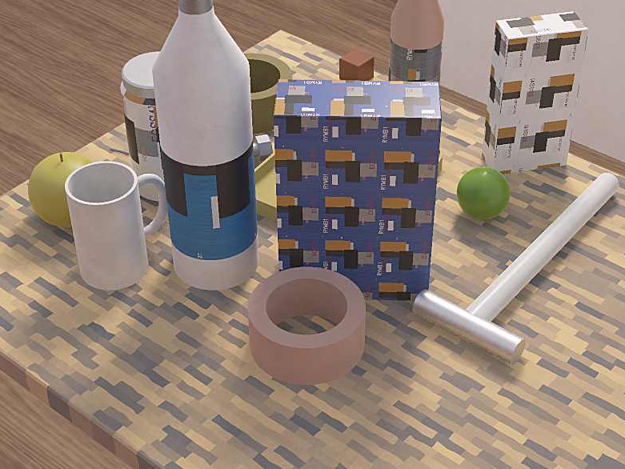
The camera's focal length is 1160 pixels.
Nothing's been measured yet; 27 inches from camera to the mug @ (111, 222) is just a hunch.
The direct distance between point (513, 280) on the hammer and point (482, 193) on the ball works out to 4.5 inches.
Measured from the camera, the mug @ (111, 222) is 43.9 inches away.
